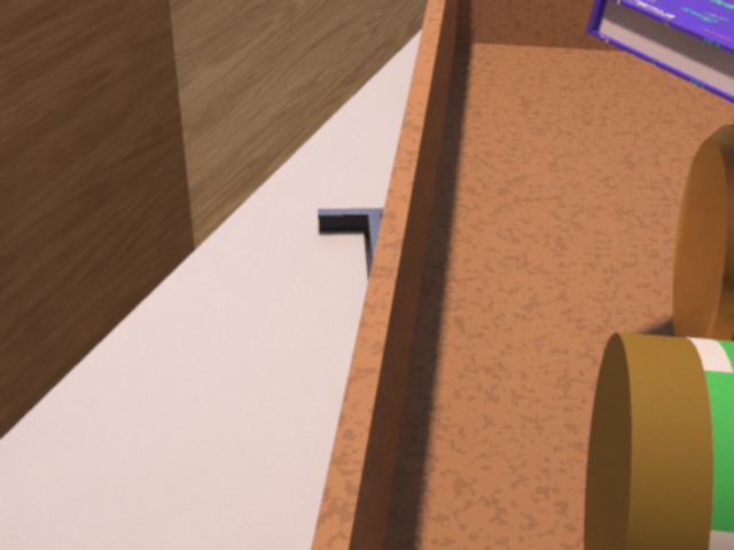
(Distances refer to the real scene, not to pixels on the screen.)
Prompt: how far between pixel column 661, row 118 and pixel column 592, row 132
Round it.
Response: 3 cm.

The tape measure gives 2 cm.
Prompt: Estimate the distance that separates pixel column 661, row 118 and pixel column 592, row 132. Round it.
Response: 2 cm.

